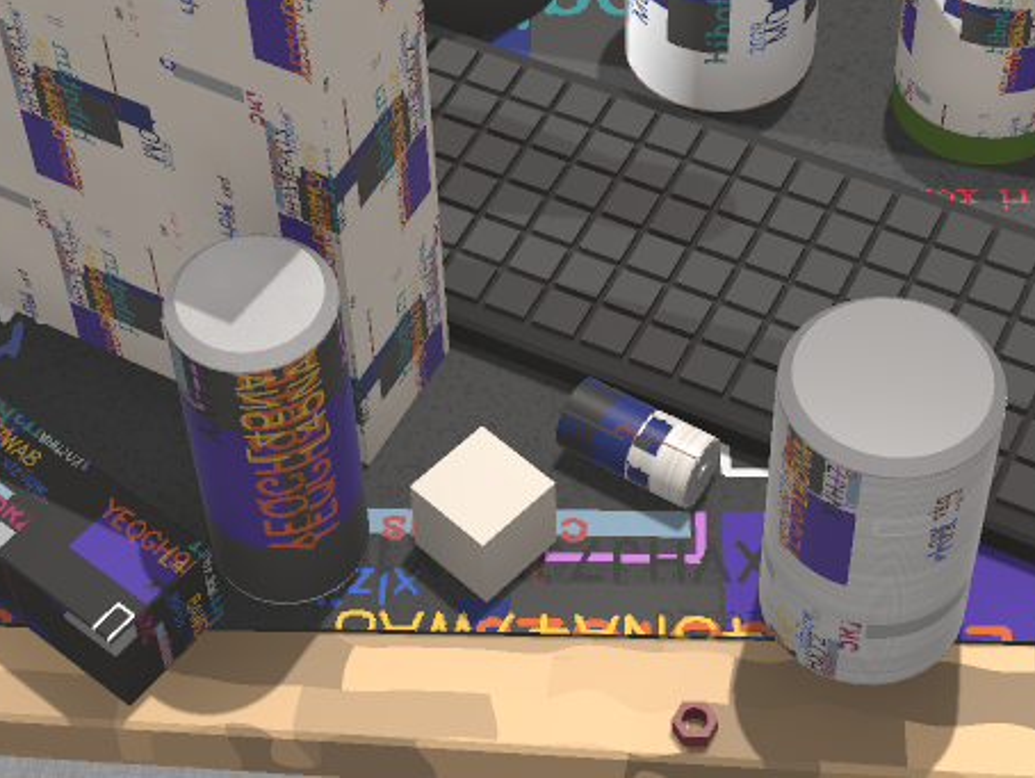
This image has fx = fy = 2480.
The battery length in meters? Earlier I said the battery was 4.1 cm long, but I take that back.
0.053 metres

